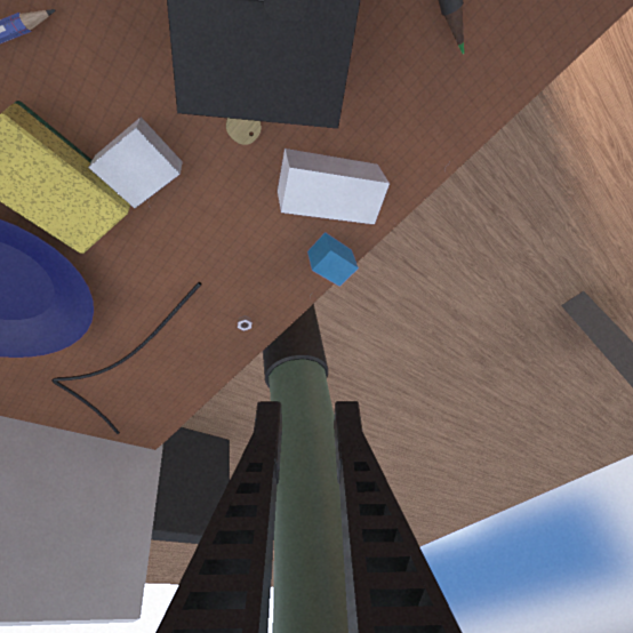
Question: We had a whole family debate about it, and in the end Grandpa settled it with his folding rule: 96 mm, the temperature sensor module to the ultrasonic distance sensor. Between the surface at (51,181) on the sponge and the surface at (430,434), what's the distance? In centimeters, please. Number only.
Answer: 271.5

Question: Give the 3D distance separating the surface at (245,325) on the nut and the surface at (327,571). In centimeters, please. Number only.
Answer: 27.9

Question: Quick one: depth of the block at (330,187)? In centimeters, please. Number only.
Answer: 33.9

